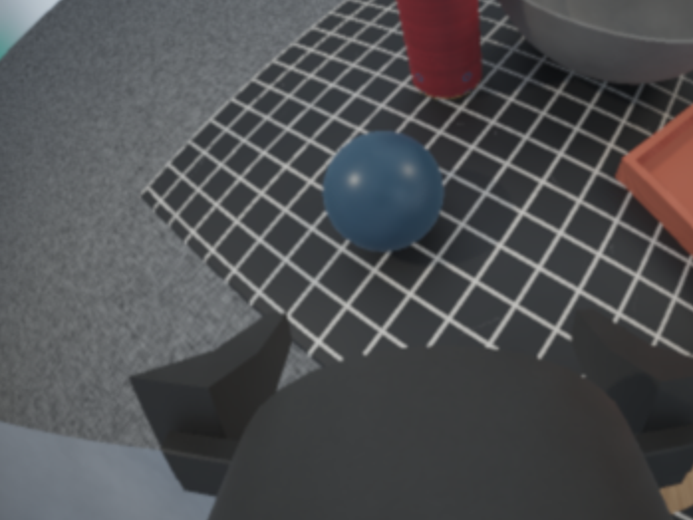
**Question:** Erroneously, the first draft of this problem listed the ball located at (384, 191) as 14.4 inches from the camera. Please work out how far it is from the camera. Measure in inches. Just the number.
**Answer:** 8.2

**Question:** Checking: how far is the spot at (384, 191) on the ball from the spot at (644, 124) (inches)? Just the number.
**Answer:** 7.9

